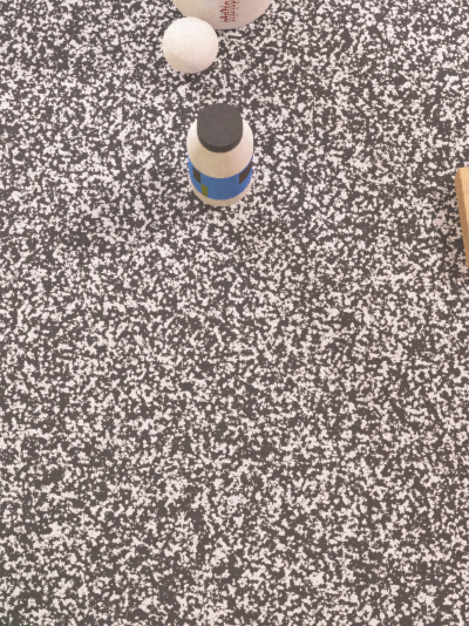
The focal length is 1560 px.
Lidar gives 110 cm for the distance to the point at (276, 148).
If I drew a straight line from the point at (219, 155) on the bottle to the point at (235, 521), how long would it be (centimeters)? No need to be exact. 24 cm
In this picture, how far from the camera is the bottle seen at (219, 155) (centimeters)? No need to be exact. 101 cm
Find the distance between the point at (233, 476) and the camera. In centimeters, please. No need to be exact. 105 cm
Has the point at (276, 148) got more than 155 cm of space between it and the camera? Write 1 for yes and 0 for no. 0
